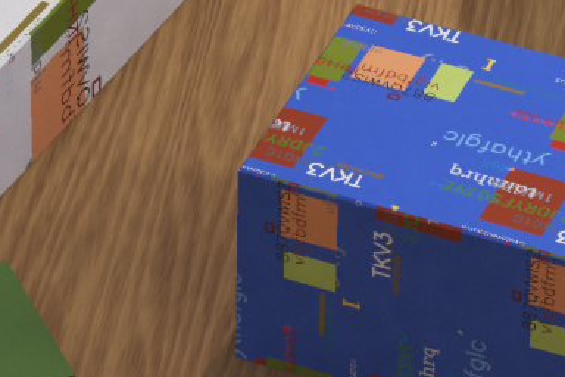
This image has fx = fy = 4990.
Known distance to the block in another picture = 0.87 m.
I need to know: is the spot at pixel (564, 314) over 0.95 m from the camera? yep
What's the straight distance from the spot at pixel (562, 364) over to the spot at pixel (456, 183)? Looks like 0.06 m.
